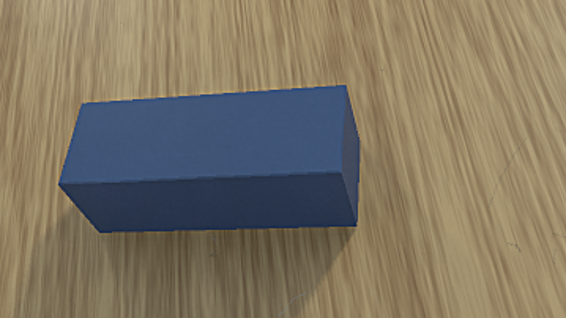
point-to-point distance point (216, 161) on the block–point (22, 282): 11.8 cm
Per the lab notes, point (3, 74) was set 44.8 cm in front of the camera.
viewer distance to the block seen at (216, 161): 32.3 cm
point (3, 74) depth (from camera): 44.8 cm
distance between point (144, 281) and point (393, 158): 12.6 cm
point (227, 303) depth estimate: 33.7 cm
